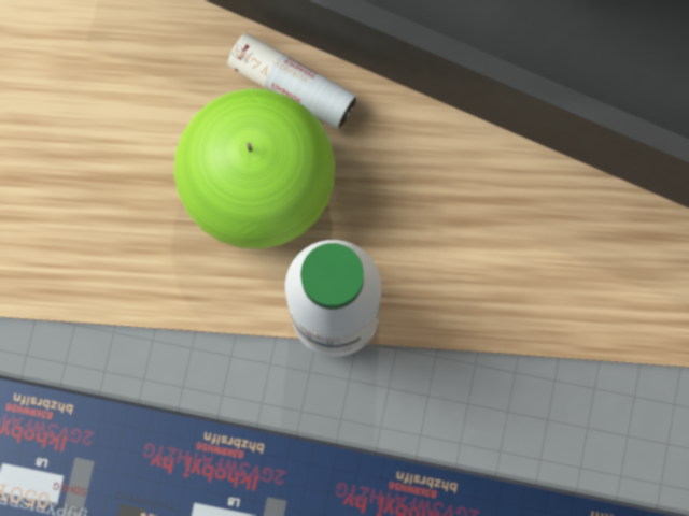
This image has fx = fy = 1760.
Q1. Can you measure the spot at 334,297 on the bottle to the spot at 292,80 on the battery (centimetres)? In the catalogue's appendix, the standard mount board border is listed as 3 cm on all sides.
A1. 16

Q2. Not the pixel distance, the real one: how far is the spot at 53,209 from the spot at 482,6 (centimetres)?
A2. 26

